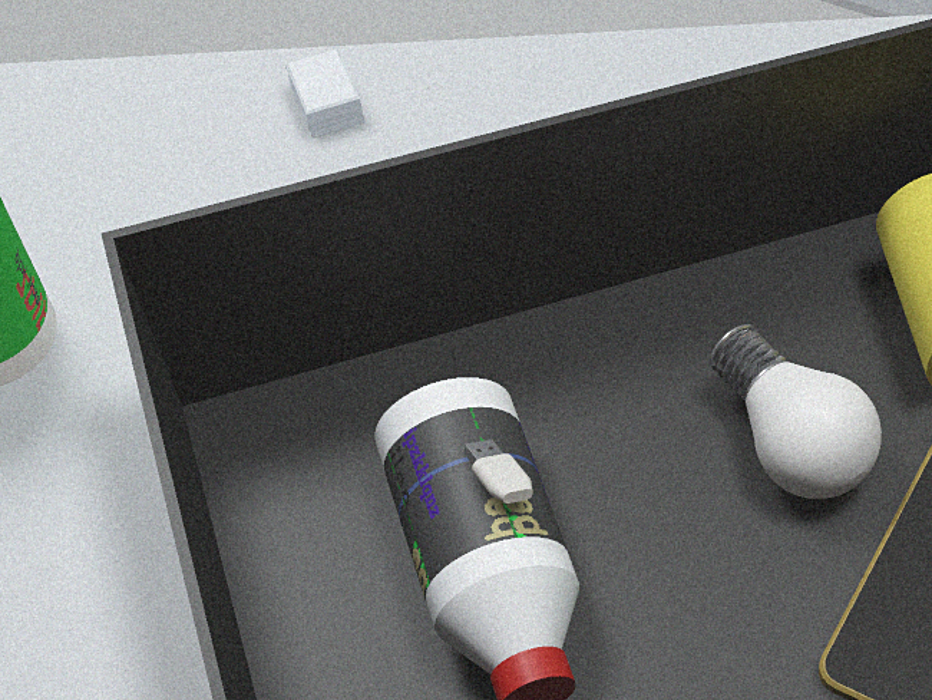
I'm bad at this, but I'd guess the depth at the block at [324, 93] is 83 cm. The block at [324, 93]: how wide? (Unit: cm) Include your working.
Distance ~ 86.0 cm
Edge pixels: (297, 101), (353, 84)
Apparent size = sqrt((353 - 297)**2 + (101 - 84)**2) = 59 px
Focal length ~ 1800 px
Actual size = distance * apparent size / focal length = 86.0 * 59 / 1800 = 2.8 cm
